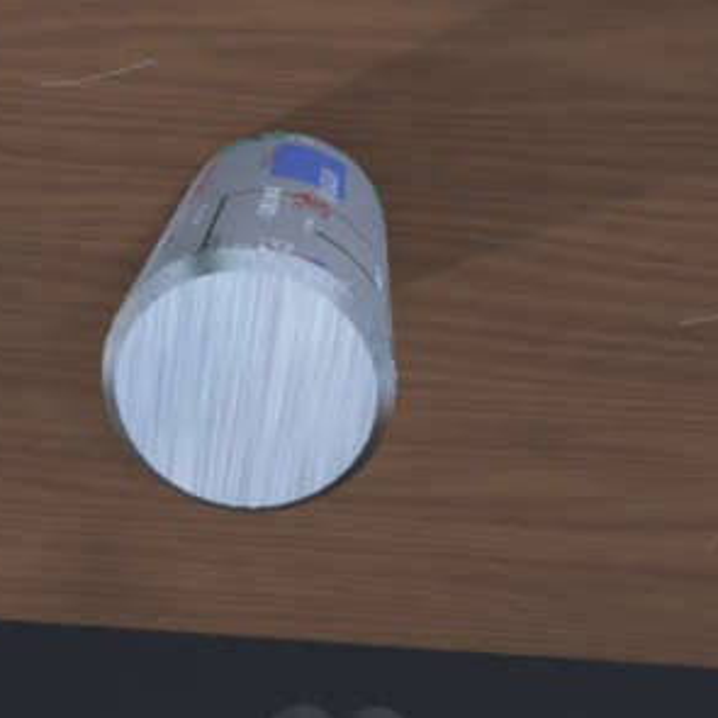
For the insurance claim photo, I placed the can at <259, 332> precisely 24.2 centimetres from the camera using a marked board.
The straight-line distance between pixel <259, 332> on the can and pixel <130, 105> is 14.5 centimetres.
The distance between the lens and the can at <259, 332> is 24.2 centimetres.
